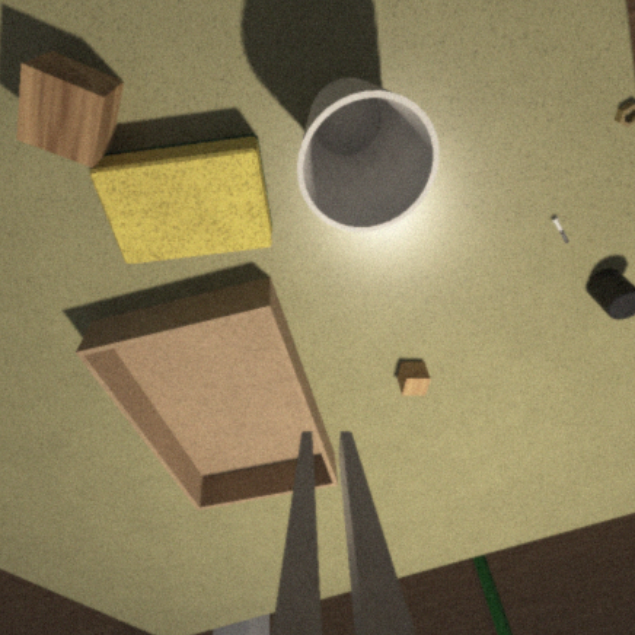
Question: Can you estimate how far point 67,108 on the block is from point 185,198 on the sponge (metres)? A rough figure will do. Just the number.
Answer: 0.08

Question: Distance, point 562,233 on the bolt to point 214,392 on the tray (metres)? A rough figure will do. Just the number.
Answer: 0.34

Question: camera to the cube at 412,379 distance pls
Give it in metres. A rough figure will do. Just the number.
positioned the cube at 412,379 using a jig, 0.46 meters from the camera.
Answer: 0.46

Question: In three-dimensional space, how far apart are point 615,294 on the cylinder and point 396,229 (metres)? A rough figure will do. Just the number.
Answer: 0.19

